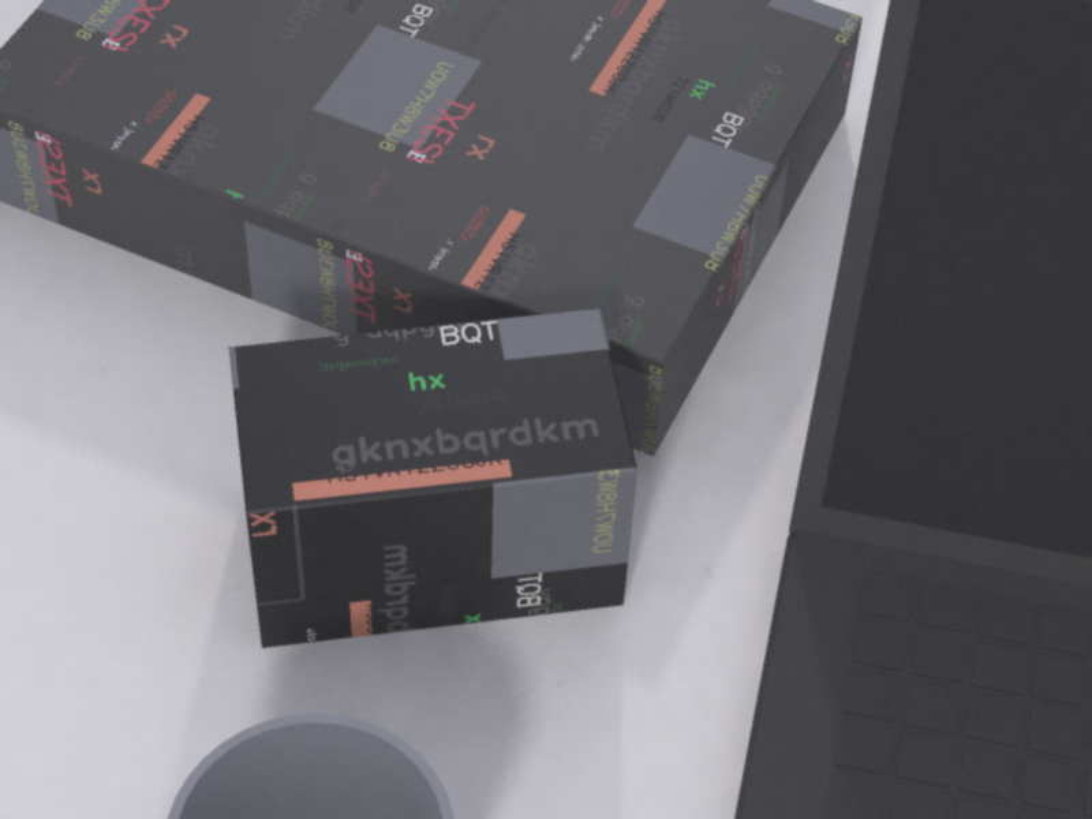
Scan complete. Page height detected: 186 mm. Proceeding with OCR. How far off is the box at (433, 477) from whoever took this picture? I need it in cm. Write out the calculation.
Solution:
Actual span ≈ 11.7 cm
Edge pixels: (245, 497), (633, 454)
Span in pixels = √((633 - 245)² + (497 - 454)²) = 390 px
Focal length ≈ 2380 px
Depth = focal length × actual span / span in pixels = 2380 × 11.7 / 390 = 71.4 cm
